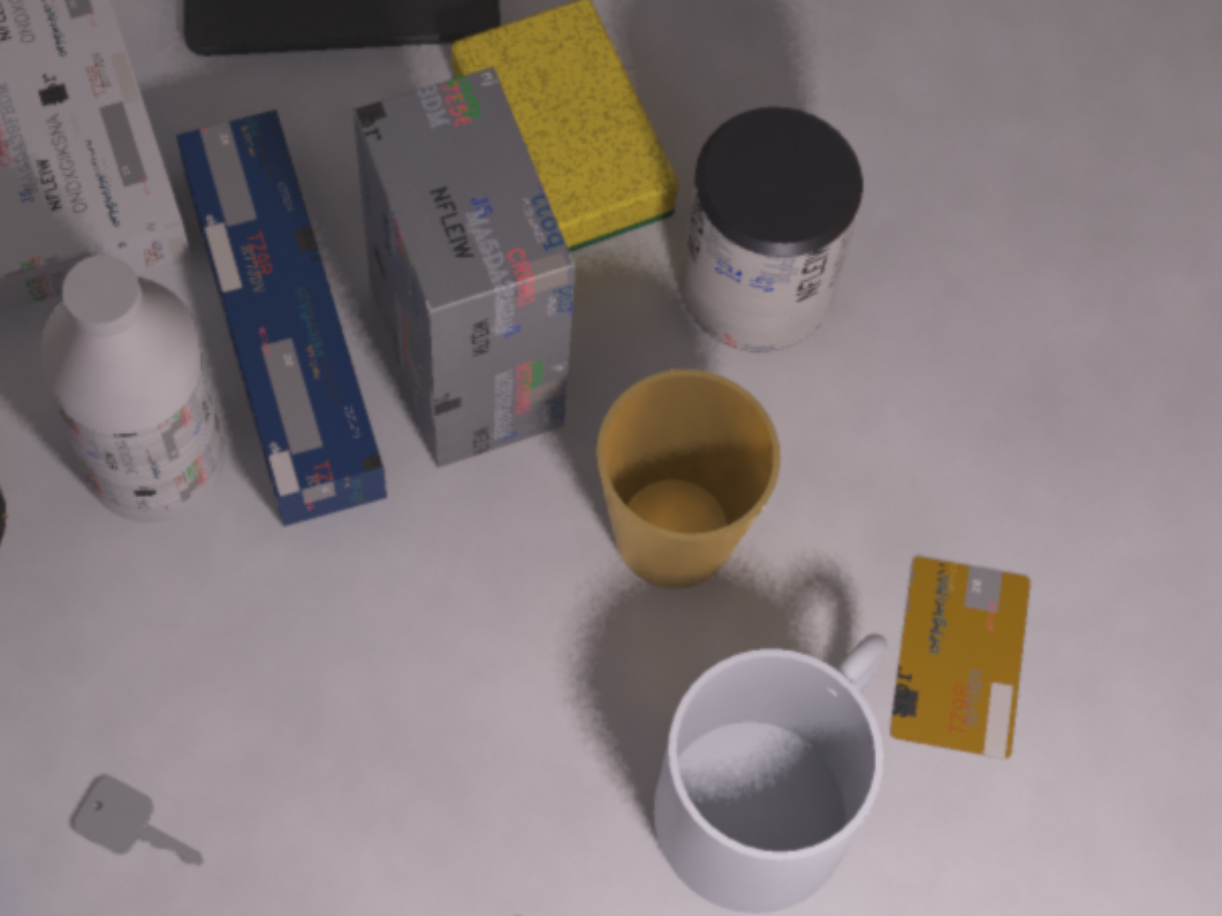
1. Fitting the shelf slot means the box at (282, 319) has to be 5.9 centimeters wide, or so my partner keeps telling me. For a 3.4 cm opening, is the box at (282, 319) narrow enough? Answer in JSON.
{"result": false}
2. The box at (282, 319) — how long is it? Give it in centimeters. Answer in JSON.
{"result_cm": 19.4}
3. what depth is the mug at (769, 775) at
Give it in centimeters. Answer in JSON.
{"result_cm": 111.8}
